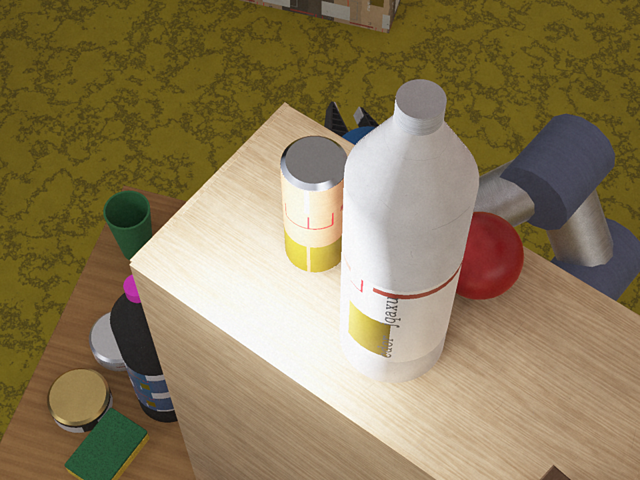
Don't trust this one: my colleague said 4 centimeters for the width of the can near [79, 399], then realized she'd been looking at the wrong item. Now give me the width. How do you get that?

Depth ≈ 144.3 cm
Edges: (56, 422), (102, 376)
Size in the image = sqrt((102 - 56)^2 + (422 - 376)^2) = 65 px
Focal length ≈ 1060 px
Actual size = depth * size in the image / focal length = 144.3 * 65 / 1060 = 8.8 cm
